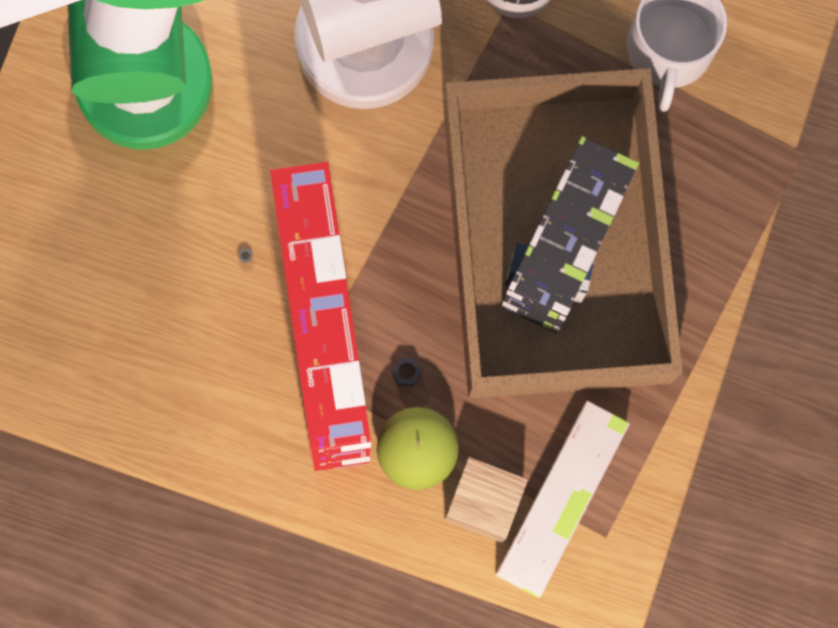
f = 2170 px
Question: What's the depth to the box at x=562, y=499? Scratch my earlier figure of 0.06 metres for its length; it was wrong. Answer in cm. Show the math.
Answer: Physical span ≈ 18.8 cm
Opposite edges: (517, 586), (608, 412)
Span in pixels = sqrt((608 - 517)^2 + (586 - 412)^2) = 196 px
Distance from the camera = focal length * physical span / span in pixels = 2170 * 18.8 / 196 = 208.1 cm
